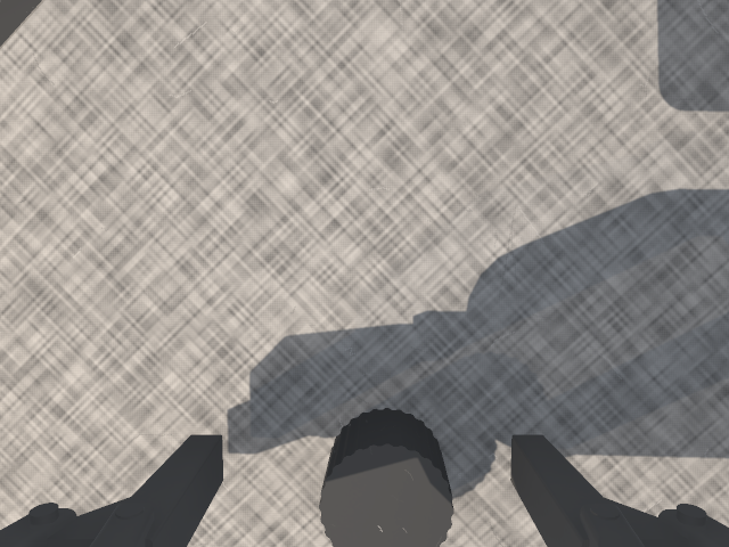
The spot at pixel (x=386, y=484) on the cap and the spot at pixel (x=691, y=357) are 9 centimeters apart.
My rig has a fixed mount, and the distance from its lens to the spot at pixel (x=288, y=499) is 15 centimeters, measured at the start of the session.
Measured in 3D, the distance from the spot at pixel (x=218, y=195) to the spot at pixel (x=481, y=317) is 8 centimeters.
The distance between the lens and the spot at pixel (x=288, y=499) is 15 centimeters.
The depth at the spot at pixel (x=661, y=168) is 14 centimeters.
